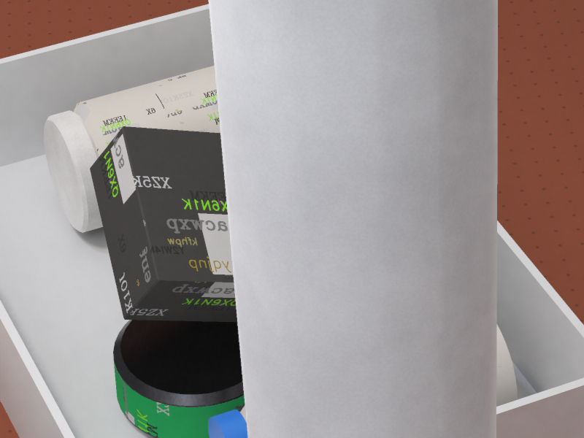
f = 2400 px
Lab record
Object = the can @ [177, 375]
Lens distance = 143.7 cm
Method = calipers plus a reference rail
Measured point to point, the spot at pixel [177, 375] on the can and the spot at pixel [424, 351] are 61.8 cm apart.
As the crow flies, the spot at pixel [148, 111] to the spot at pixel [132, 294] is 19.9 cm.
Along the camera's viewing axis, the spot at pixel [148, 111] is 157 cm out.
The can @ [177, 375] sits 143.7 cm from the camera.
